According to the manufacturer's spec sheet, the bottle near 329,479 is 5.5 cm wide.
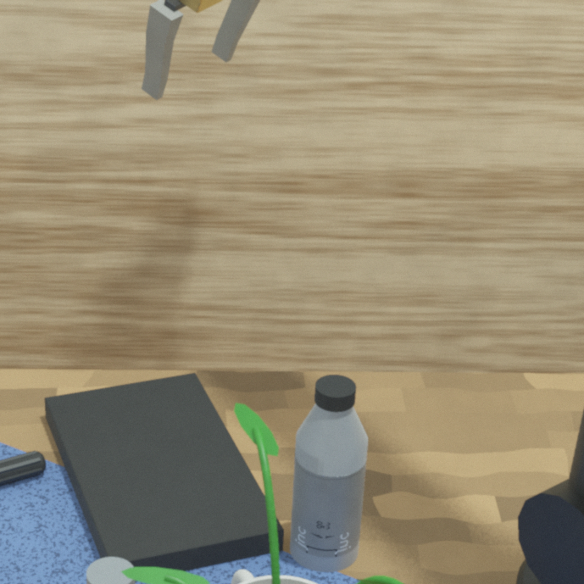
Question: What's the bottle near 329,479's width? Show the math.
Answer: Real span ≈ 5.5 cm, as given
No estimate is needed, so the answer is 5.5 cm.
